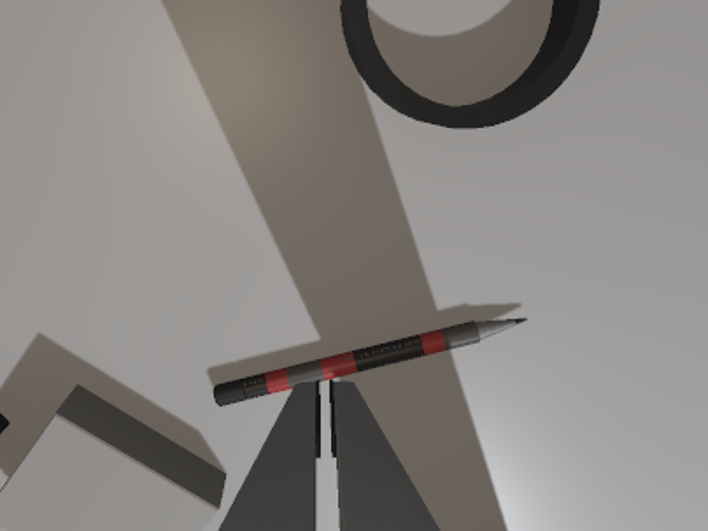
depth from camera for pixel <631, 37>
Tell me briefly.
Approximately 243 mm.
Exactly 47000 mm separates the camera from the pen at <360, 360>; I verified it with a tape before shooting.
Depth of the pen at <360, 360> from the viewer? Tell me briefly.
Roughly 263 mm. The 47000 mm figure must have the wrong number or unit.
